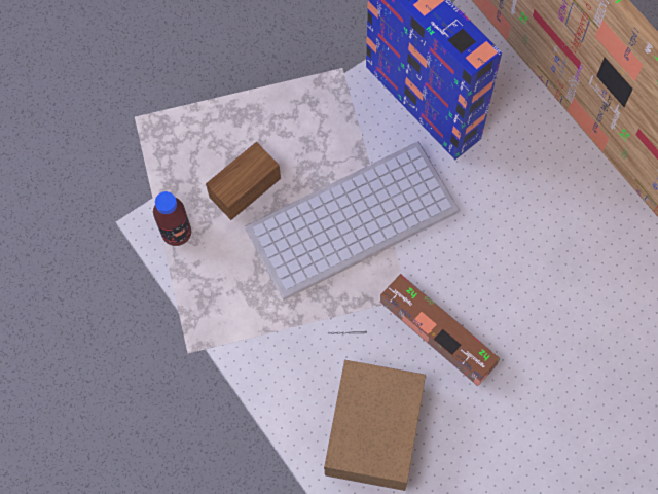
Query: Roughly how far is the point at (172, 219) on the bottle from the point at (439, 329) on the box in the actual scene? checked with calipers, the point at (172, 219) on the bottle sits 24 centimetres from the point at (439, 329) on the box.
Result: 24 centimetres
